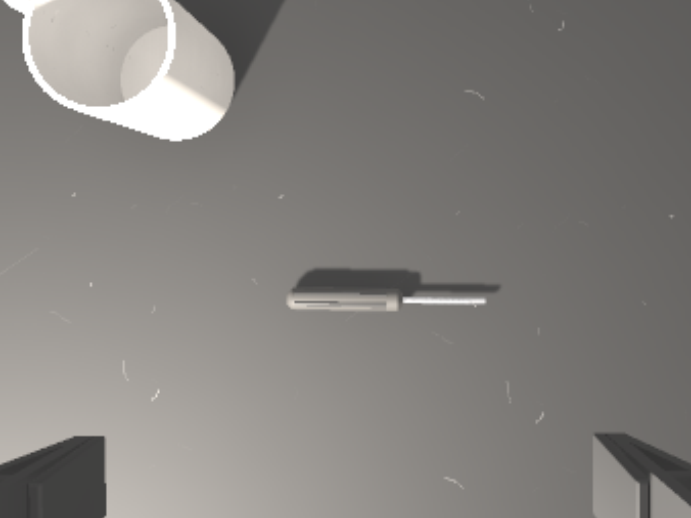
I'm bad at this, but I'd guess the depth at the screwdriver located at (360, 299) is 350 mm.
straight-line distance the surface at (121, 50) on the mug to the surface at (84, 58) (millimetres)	43
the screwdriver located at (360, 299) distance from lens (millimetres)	443
